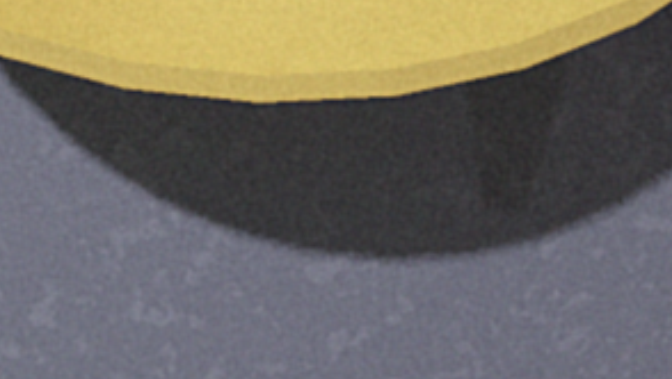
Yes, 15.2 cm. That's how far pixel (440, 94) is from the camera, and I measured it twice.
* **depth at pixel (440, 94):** 15.2 cm
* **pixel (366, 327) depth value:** 17.3 cm
